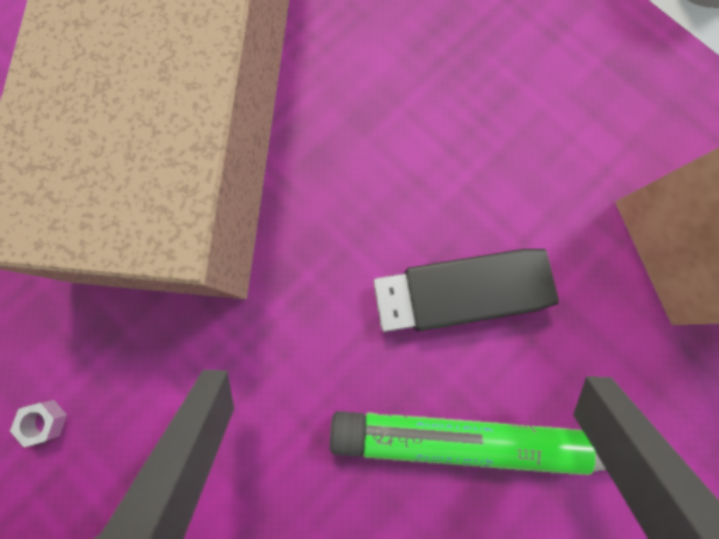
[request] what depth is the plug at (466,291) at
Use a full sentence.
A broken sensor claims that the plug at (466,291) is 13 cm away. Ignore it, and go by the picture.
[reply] The distance between the lens and the plug at (466,291) is 10.6 cm.
